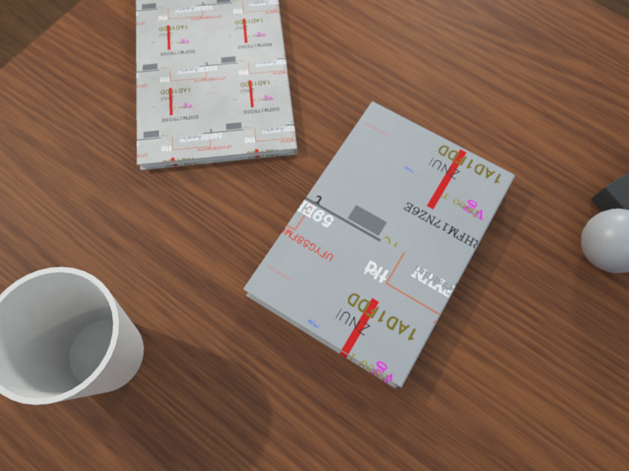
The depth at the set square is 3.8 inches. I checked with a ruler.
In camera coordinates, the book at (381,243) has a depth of 14.8 inches.
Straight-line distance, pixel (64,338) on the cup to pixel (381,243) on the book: 9.1 inches.
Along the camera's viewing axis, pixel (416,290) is 14.4 inches out.
